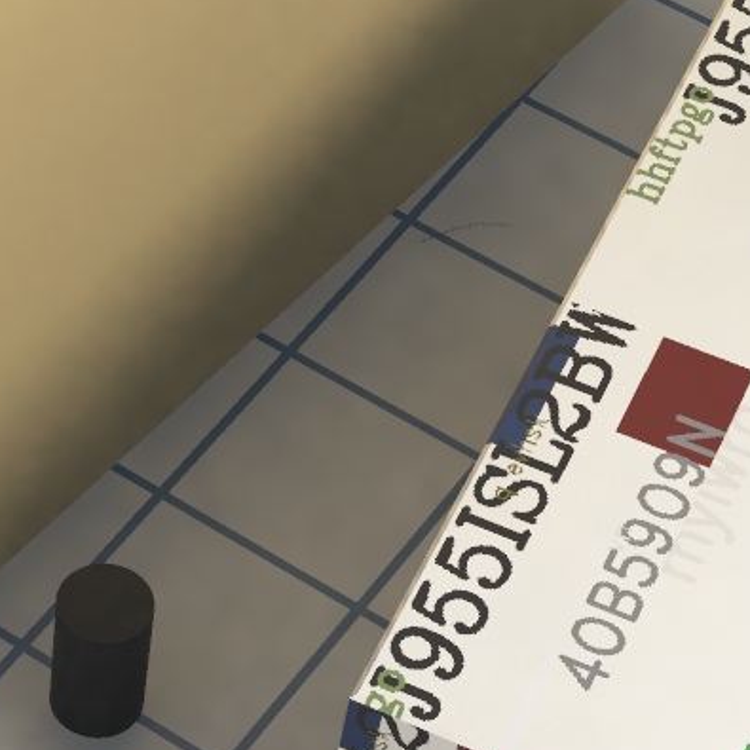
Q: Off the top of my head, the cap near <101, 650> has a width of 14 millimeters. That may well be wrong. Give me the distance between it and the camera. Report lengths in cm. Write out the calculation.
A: True span ≈ 1.6 cm
Endpoints: (54, 647), (149, 654)
Span in pixels = √((149 − 54)² + (654 − 647)²) = 95 px
Focal length ≈ 2980 px
Depth = focal length × true span / span in pixels = 2980 × 1.6 / 95 = 50.2 cm
